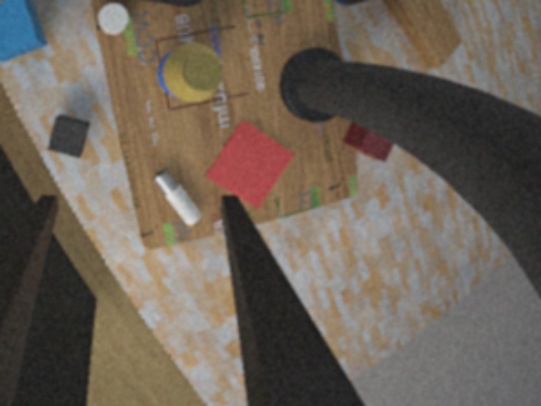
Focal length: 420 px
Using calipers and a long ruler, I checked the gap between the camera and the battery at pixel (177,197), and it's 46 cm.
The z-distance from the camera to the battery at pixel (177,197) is 46 cm.
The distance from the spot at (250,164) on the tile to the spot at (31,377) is 62.8 cm.
